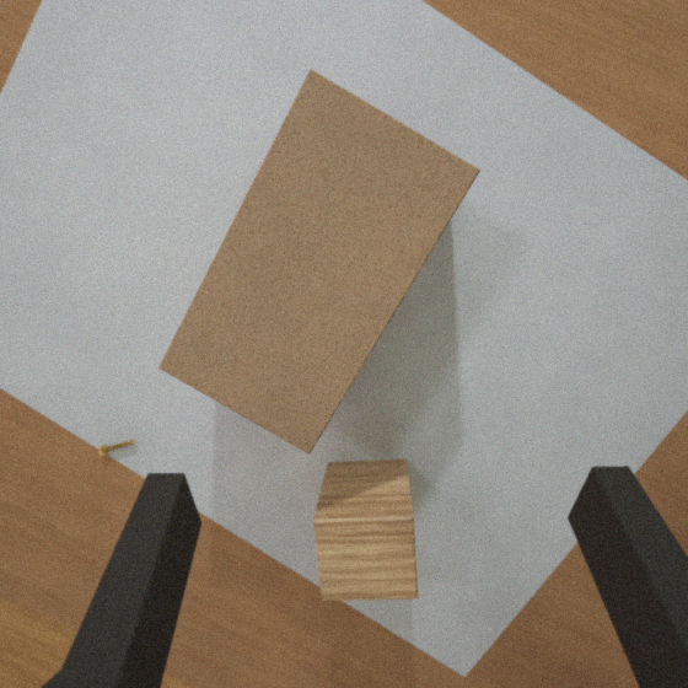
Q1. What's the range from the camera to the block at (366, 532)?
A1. 25 cm

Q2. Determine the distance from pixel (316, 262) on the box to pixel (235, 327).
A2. 5 cm

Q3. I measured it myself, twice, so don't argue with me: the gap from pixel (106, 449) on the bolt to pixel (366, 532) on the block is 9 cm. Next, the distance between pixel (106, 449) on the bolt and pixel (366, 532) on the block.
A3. 9 cm

